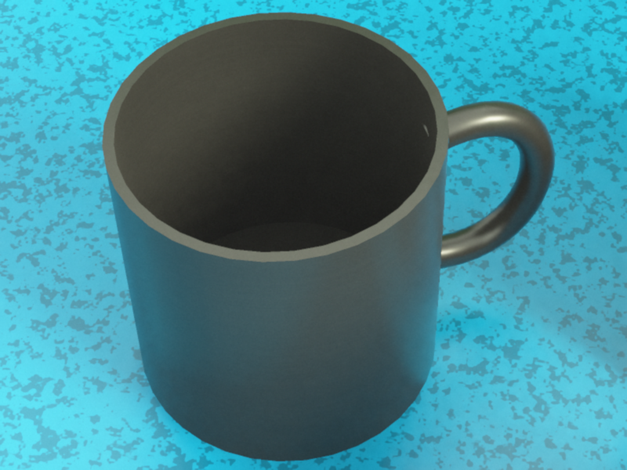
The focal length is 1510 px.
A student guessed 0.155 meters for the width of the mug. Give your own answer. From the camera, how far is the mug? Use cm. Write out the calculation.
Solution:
Real size ~ 11.2 cm
Endpoints: (108, 110), (437, 321)
Size in the image = sqrt((437 - 108)**2 + (321 - 110)**2) = 391 px
Depth = focal length * real size / size in the image = 1510 * 11.2 / 391 = 43.3 cm
